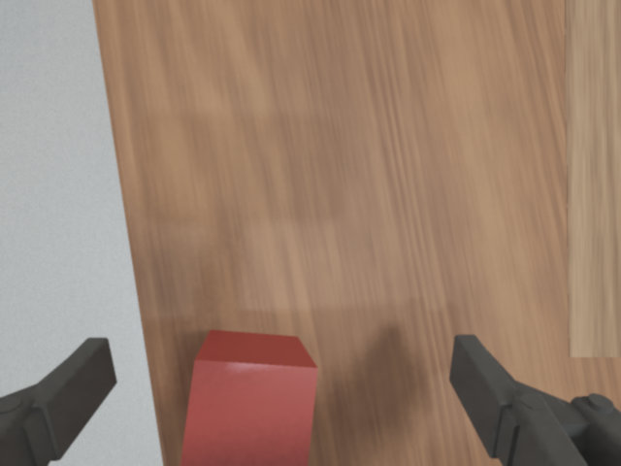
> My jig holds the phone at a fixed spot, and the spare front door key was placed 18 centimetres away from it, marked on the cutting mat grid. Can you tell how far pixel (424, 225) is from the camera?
about 14.6 centimetres
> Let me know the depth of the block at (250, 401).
about 9.2 centimetres
